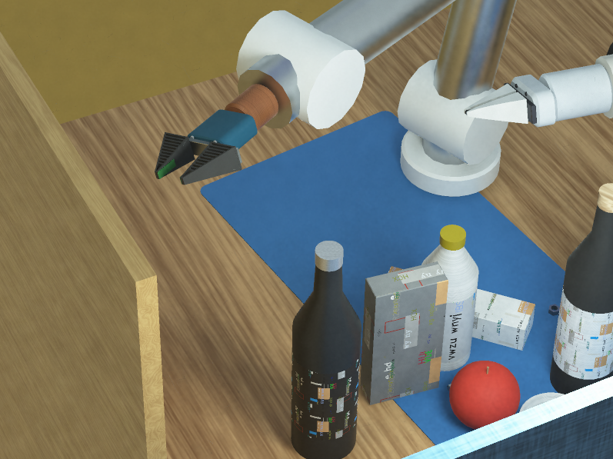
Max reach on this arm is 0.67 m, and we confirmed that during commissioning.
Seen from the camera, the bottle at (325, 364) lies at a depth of 2.04 m.
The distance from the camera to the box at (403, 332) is 2.15 m.
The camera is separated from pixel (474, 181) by 2.48 m.
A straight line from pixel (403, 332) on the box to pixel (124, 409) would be 0.44 m long.
